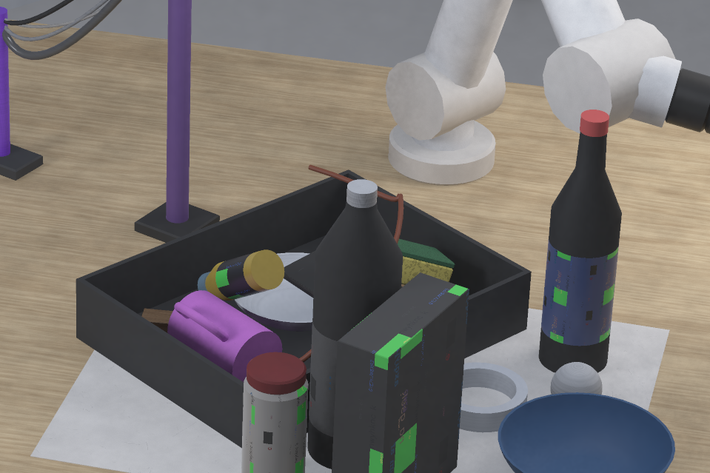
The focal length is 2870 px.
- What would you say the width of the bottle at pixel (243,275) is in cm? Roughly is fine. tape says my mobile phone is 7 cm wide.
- ~4 cm
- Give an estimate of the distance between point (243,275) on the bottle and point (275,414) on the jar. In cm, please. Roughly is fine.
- ~31 cm
